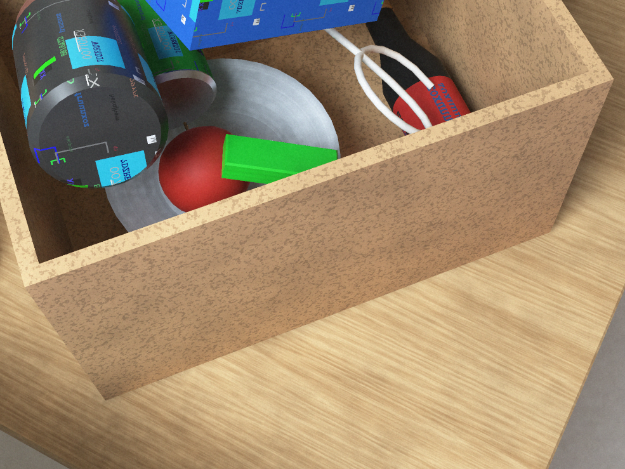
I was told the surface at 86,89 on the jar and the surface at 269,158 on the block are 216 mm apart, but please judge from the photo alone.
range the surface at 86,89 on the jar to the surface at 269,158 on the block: 160 mm
